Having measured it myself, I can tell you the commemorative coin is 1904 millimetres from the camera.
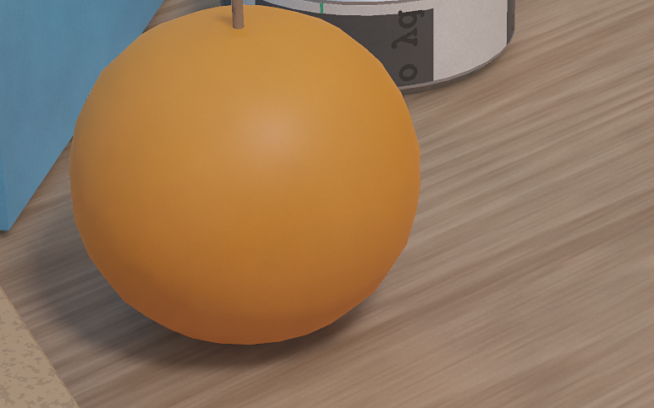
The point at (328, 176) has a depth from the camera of 510 millimetres.
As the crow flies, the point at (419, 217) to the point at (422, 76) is 67 millimetres.
